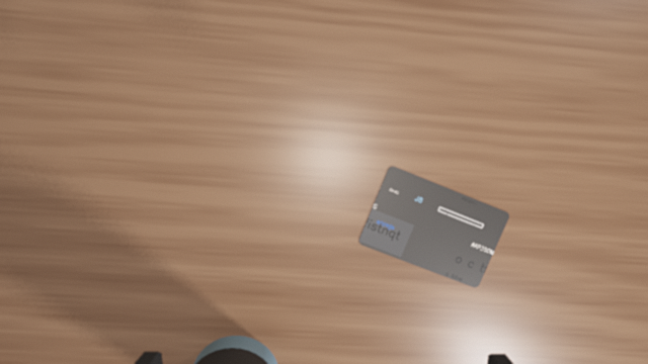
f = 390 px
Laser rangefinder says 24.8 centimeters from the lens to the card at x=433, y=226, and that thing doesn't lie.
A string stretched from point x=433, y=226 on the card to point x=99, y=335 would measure 22.2 centimeters.
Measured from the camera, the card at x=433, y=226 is 24.8 centimeters away.
